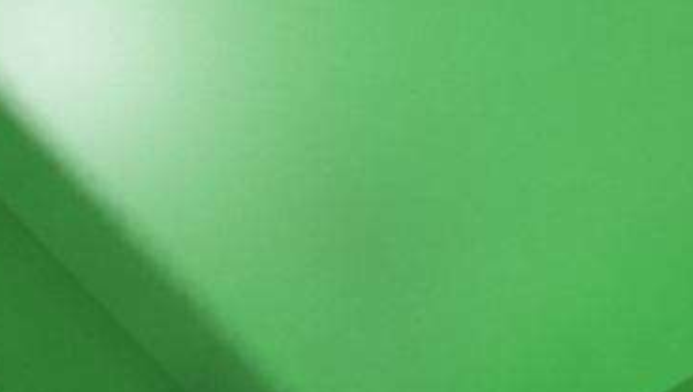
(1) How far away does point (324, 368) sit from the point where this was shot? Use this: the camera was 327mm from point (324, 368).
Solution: It's 327mm.
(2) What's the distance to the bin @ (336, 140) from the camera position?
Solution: The camera is 296mm from the bin @ (336, 140).
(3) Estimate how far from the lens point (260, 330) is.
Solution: It's 321mm away.
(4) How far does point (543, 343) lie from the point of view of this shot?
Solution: 325mm.
